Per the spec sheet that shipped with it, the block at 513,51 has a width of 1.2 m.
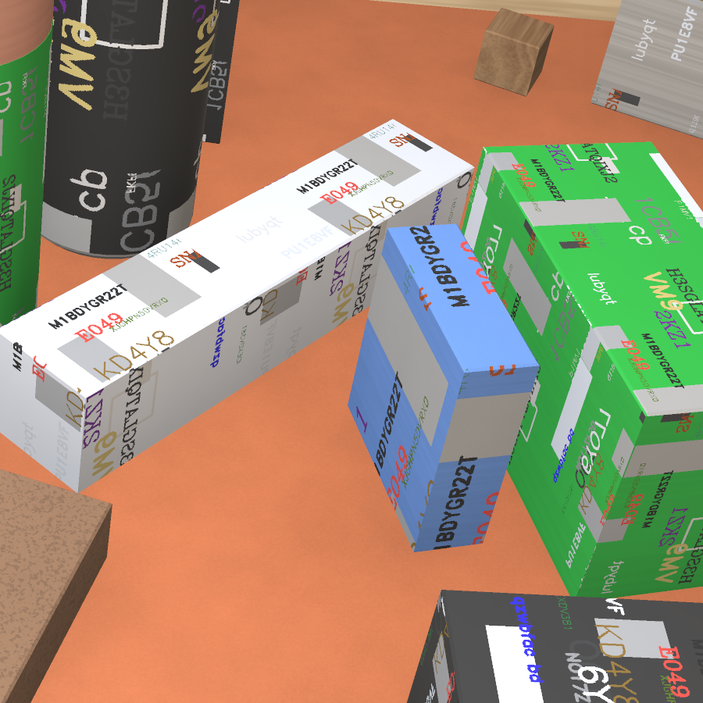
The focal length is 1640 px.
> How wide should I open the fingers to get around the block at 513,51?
About 1.2 inches, going by the photo. Is 1.2 m a typo?
